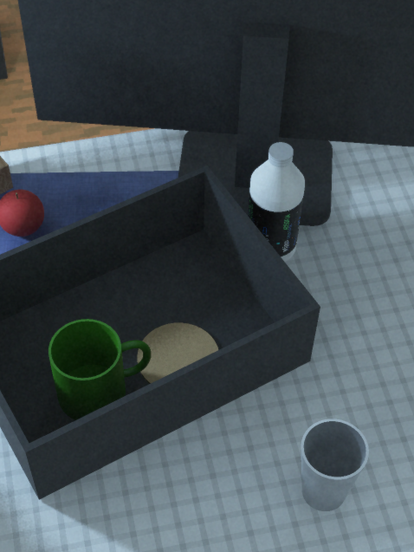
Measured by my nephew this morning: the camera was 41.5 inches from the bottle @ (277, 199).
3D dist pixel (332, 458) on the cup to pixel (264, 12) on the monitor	17.5 inches.
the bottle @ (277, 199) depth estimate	41.5 inches.
